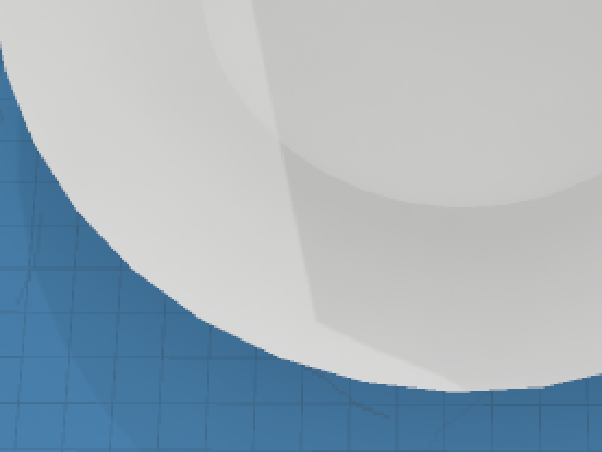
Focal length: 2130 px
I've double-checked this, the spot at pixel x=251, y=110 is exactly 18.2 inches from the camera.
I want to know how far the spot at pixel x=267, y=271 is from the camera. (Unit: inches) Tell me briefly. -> 17.3 inches.
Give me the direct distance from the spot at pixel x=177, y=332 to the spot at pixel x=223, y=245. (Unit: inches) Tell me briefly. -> 0.9 inches
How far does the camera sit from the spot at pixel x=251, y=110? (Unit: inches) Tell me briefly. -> It's 18.2 inches.
